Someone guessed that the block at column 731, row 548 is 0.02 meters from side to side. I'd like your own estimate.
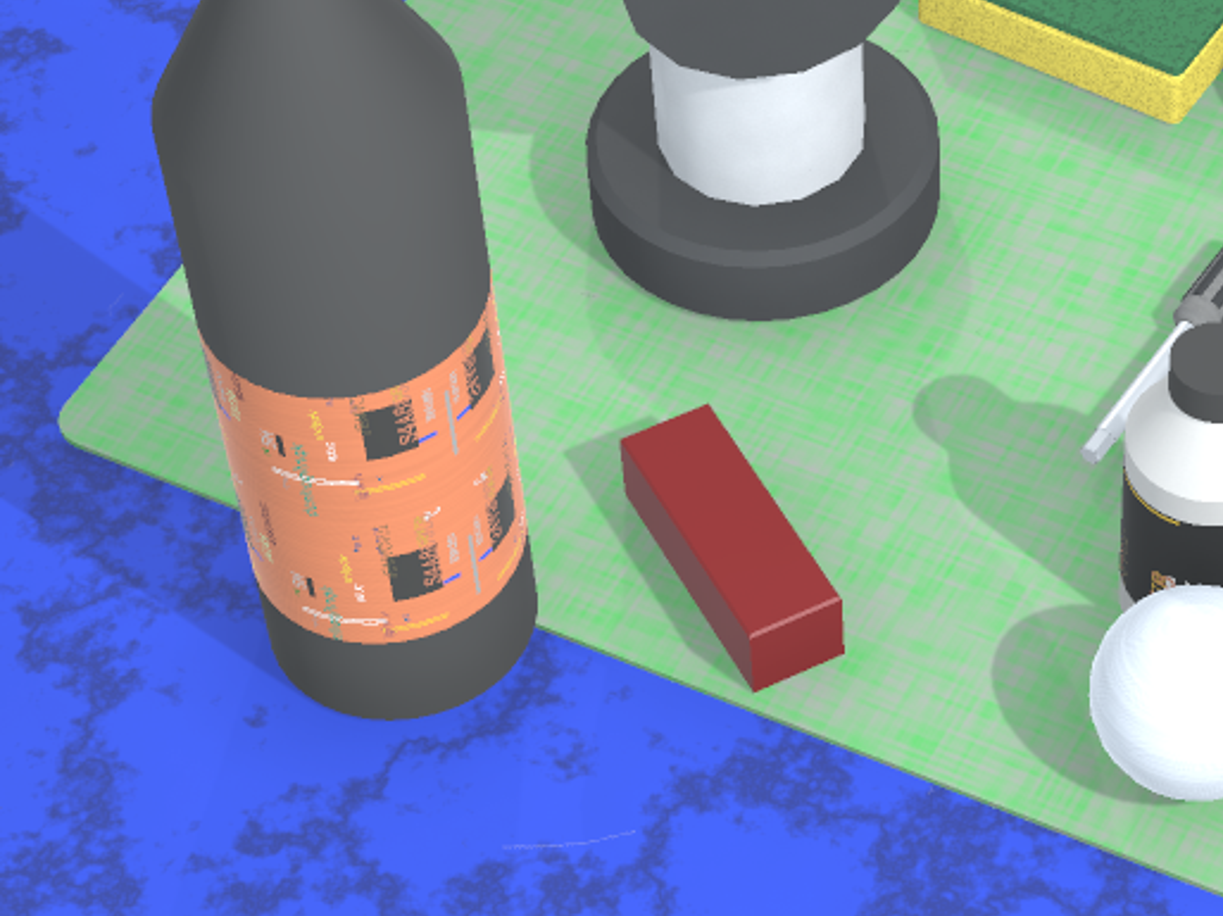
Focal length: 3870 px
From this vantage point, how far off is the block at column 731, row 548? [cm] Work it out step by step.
Actual span ≈ 4.0 cm
Edge pixels: (680, 579), (782, 513)
Span in pixels = √((782 - 680)² + (579 - 513)²) = 121 px
Depth = focal length · actual span / span in pixels = 3870 · 4.0 / 121 = 127.9 cm
